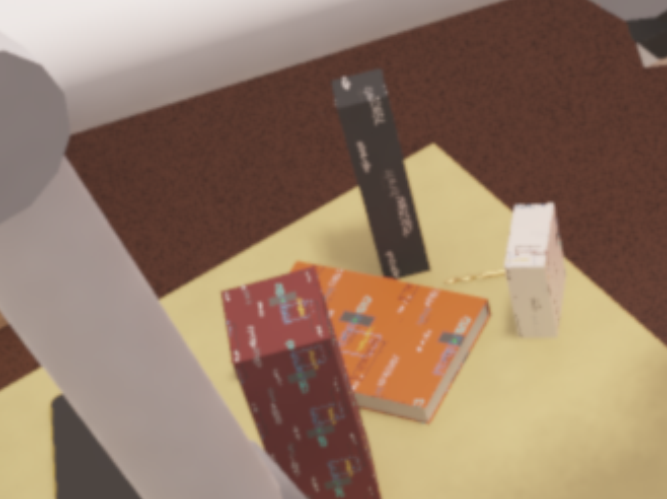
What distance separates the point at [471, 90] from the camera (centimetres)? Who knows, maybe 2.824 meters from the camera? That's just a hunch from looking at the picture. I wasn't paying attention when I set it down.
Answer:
approximately 296.2 centimeters
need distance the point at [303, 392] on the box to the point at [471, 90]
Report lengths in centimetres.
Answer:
approximately 172.2 centimeters
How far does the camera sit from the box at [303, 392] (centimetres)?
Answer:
approximately 129.4 centimeters
